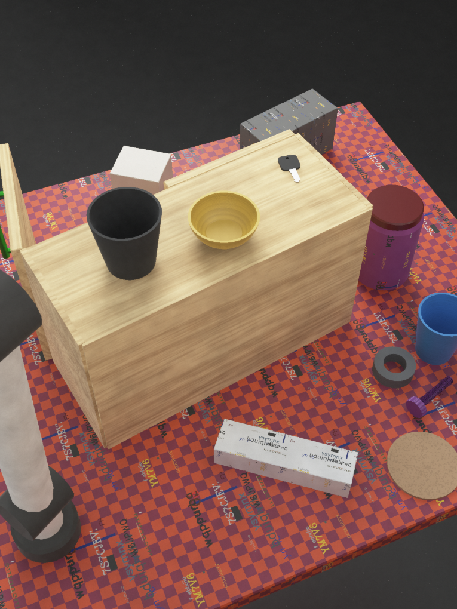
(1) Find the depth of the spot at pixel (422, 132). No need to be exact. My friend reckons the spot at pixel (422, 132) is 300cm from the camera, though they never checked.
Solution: 284cm
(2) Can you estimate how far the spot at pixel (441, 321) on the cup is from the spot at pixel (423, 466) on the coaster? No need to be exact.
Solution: 22cm
